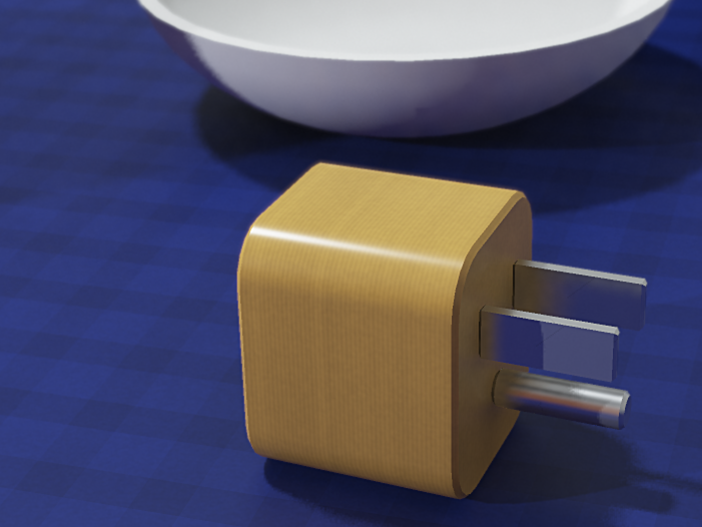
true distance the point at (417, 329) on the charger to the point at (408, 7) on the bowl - 17.5 cm
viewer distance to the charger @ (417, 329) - 18.8 cm
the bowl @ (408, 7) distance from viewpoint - 35.2 cm
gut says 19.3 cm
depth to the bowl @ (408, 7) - 35.2 cm
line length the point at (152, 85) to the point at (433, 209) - 14.7 cm
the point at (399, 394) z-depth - 19.3 cm
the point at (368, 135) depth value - 29.9 cm
